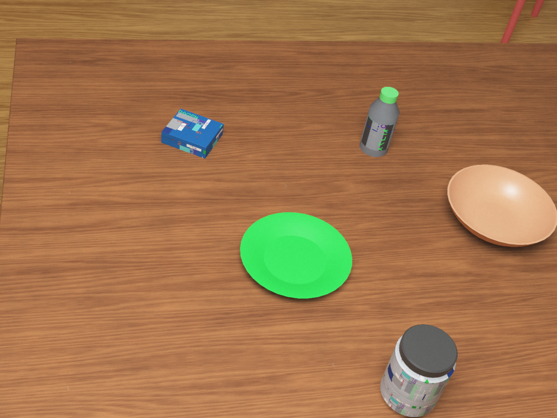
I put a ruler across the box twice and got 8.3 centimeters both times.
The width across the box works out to 8.3 centimeters.
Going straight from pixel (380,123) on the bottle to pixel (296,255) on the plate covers 27.5 centimeters.
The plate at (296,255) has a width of 15.6 centimeters.
